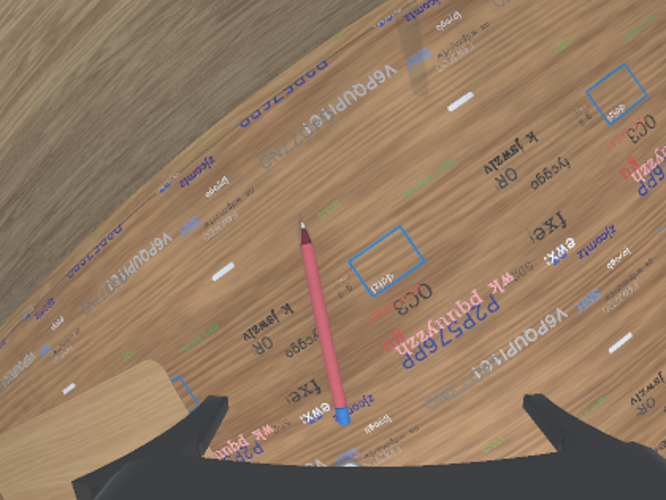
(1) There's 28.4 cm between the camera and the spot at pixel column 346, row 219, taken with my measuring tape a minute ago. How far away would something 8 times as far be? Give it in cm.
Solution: 227.2
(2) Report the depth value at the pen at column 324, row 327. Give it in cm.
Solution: 28.2
